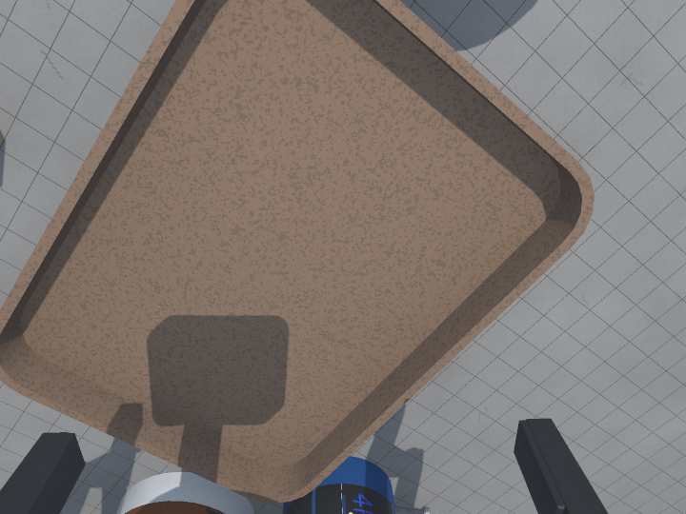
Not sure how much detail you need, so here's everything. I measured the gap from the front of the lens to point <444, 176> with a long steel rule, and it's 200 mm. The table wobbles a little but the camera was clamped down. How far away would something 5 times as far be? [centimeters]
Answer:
100 cm.
